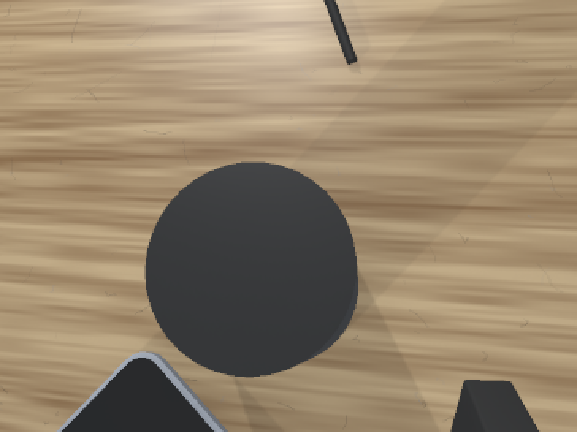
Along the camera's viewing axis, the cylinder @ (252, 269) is 15.5 centimetres out.
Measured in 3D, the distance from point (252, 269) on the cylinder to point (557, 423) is 12.7 centimetres.
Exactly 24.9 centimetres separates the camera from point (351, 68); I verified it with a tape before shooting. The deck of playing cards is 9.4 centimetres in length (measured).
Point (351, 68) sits 24.9 centimetres from the camera.
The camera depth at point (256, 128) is 24.9 centimetres.
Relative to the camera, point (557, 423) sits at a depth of 20.8 centimetres.
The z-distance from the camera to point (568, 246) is 22.1 centimetres.
